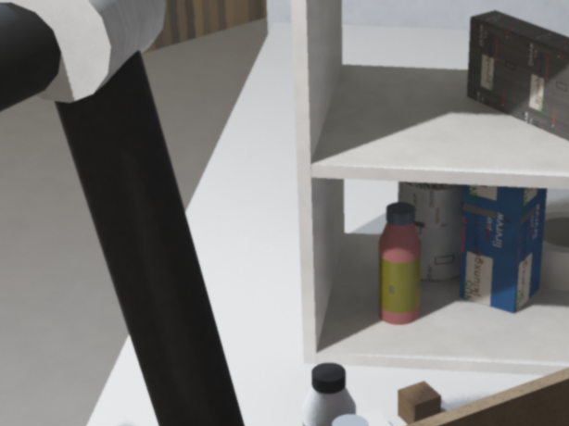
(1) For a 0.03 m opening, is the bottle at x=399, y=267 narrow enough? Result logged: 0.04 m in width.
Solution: nope
